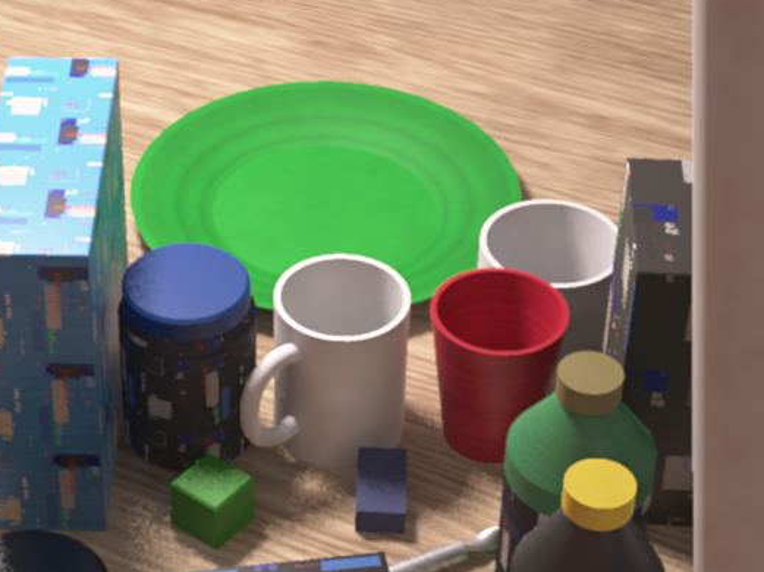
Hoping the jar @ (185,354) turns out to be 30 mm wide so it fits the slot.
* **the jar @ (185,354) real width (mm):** 71
